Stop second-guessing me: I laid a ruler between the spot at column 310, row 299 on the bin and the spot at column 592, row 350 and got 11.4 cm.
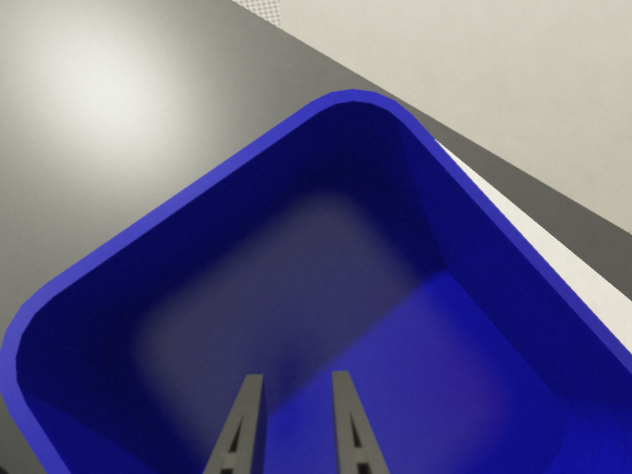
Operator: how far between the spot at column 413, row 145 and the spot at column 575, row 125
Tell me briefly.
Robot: I get 52.1 cm.
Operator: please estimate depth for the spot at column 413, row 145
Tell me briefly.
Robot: 15.8 cm from the camera.
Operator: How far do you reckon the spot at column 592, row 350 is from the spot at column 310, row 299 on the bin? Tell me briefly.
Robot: It's 11.4 cm.
